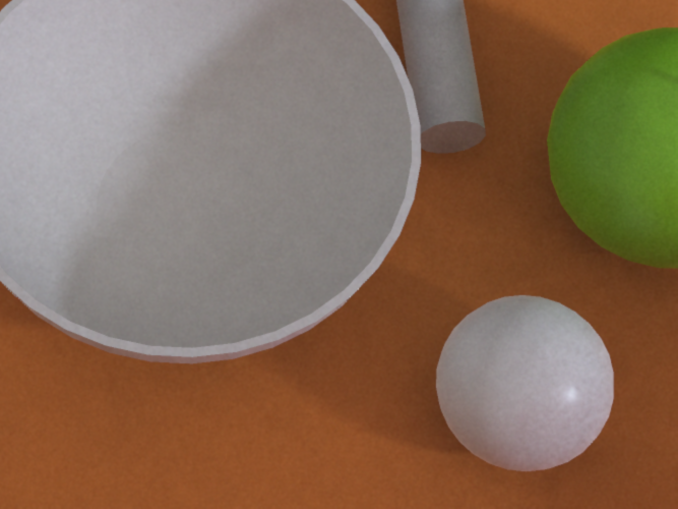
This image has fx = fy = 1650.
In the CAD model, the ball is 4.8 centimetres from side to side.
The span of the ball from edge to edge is 4.8 centimetres.
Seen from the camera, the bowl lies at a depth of 52.2 centimetres.
